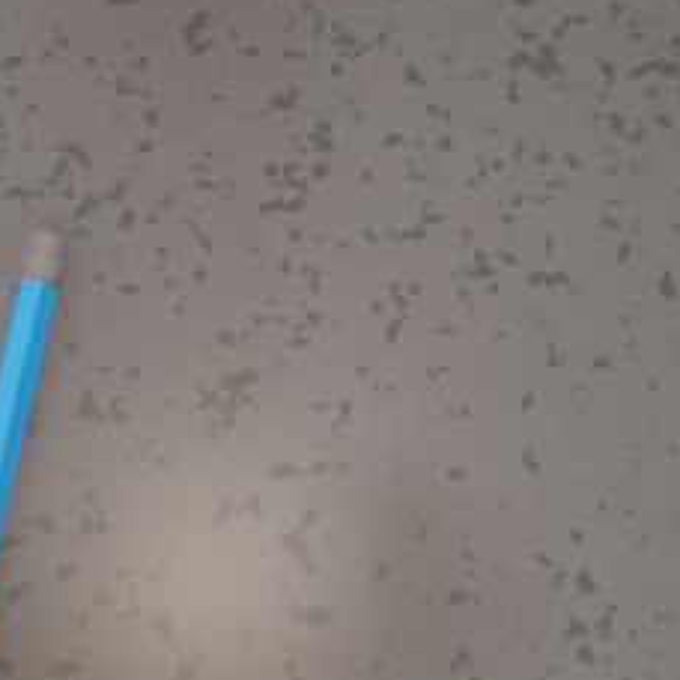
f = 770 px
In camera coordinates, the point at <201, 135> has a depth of 7.9 inches.
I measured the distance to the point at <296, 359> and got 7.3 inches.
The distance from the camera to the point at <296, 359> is 7.3 inches.
